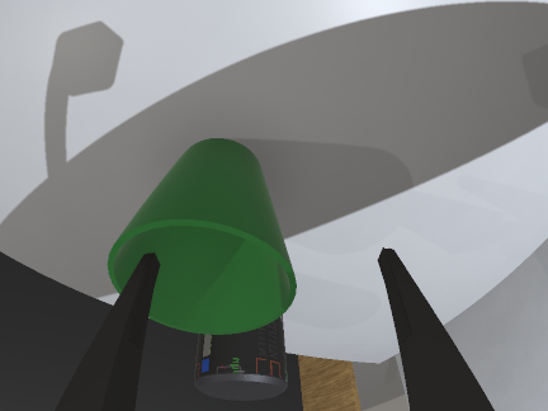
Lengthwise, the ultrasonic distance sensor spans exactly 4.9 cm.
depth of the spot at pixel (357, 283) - 28.5 cm.
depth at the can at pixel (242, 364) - 17.3 cm.
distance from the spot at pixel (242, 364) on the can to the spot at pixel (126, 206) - 15.1 cm.
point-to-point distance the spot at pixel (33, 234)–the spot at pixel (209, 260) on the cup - 21.5 cm.
